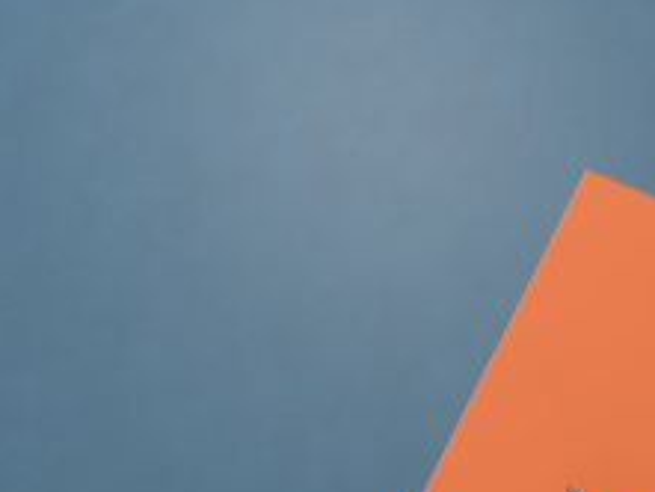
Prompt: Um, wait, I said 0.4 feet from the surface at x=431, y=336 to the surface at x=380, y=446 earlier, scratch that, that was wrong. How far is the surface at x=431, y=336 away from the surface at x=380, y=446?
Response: 0.5 feet.

